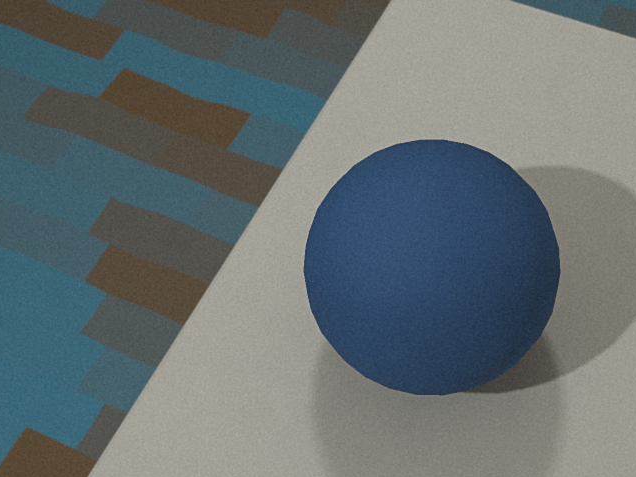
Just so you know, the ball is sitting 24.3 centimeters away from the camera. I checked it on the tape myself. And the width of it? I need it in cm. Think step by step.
Distance from the camera ≈ 24.3 cm (as stated)
Edge pixels: (341, 357), (521, 178)
Size in the image = √((521 - 341)² + (357 - 178)²) = 254 px
Focal length ≈ 1100 px
Actual size = distance from the camera × size in the image / focal length = 24.3 × 254 / 1100 = 5.6 cm
